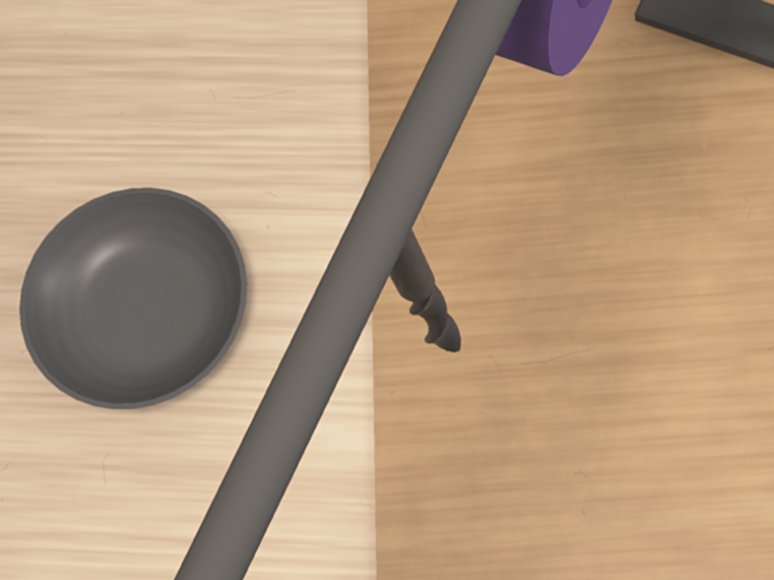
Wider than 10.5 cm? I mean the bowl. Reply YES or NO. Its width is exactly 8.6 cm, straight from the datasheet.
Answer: NO
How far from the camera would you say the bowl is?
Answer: The camera is 67.5 cm from the bowl.
